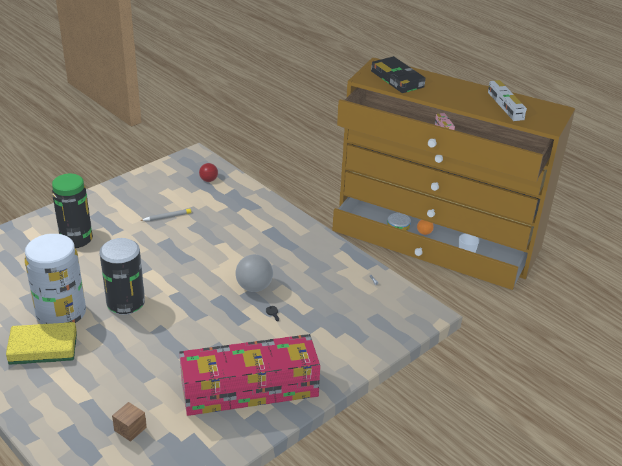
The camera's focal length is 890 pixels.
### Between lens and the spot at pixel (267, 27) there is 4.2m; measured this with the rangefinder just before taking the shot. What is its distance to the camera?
4.2m

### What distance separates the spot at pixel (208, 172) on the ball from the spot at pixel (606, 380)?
roughly 1.38m

